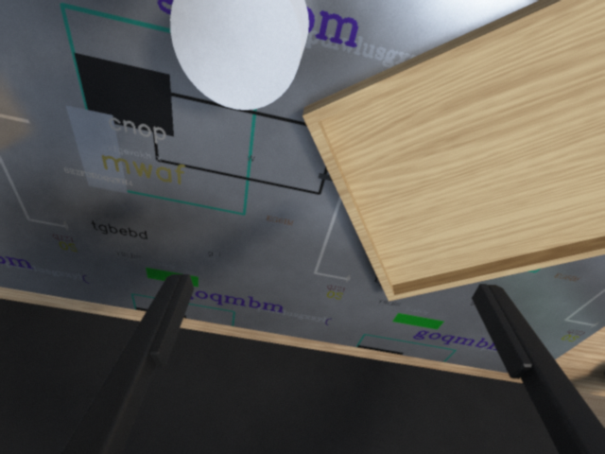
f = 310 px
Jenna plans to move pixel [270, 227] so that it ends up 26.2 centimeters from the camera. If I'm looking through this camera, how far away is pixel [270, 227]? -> roughly 21 centimeters
